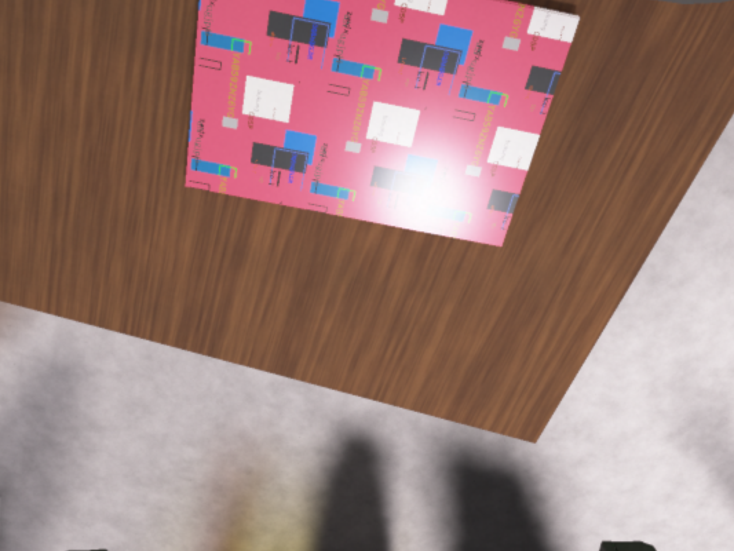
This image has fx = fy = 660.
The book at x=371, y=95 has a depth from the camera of 0.35 m.
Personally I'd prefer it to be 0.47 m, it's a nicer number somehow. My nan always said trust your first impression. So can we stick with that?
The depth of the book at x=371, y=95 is 0.35 m.
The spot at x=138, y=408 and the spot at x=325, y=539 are 0.644 m apart.
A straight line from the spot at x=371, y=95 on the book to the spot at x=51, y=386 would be 1.5 m long.
